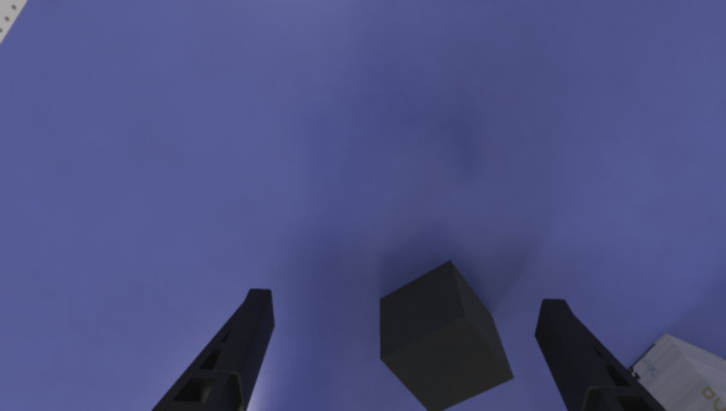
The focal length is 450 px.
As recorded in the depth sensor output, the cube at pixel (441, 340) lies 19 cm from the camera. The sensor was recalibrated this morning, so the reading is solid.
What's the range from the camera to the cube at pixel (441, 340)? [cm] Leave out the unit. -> 19
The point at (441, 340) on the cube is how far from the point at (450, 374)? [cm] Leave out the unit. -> 2
